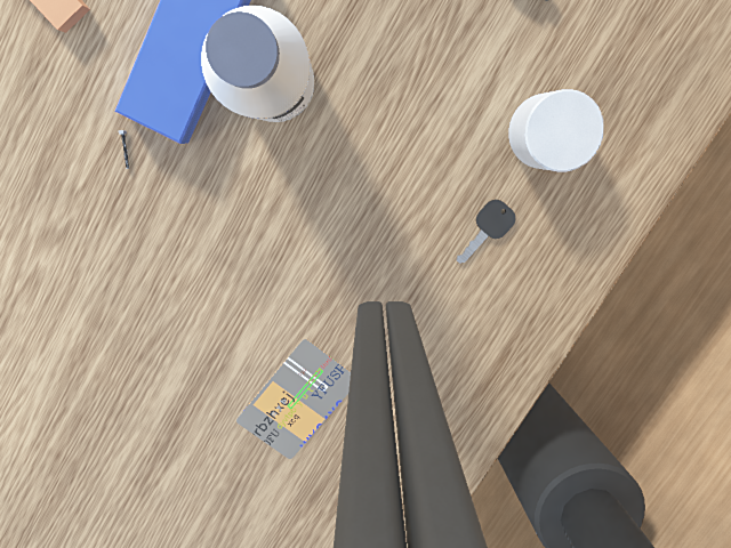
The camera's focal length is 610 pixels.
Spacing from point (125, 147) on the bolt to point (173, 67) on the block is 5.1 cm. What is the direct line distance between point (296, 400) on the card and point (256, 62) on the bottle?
about 20.9 cm
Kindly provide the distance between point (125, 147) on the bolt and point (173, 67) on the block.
5.1 cm
